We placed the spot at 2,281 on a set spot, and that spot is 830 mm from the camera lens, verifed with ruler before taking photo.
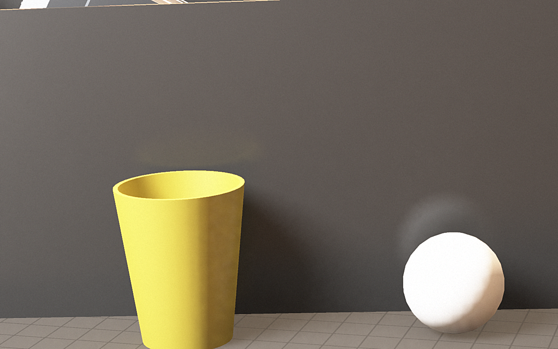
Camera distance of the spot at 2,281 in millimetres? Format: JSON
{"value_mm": 830}
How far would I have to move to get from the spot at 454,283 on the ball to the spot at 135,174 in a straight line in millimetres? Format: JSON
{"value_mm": 194}
